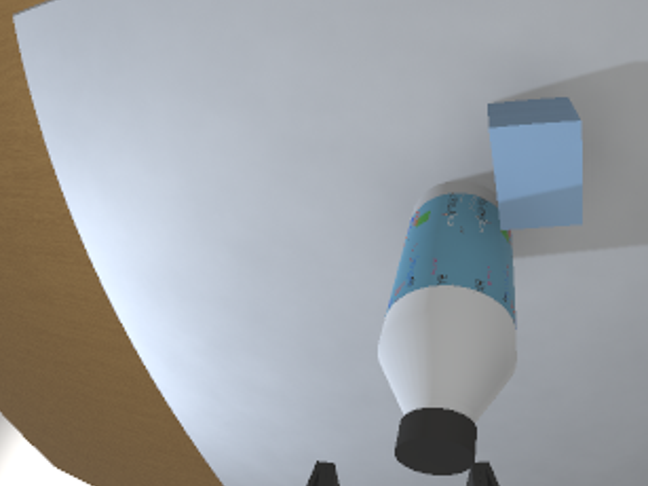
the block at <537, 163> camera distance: 0.191m.
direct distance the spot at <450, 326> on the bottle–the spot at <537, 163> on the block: 0.09m.
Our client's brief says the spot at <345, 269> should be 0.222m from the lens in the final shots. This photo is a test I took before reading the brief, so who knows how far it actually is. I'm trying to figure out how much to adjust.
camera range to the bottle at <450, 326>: 0.163m.
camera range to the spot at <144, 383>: 2.1m.
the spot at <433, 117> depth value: 0.231m.
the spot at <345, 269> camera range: 0.313m.
